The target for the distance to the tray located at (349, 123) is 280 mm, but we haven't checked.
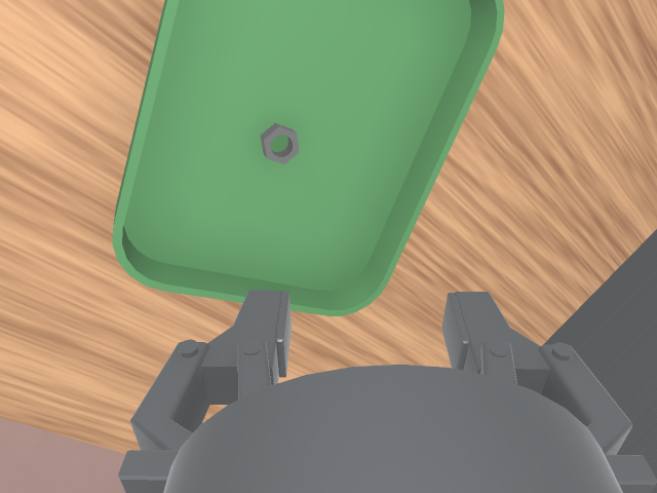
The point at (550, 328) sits 450 mm from the camera.
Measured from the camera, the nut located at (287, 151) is 285 mm away.
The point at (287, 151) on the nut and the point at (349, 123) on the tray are 42 mm apart.
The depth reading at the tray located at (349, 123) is 297 mm.
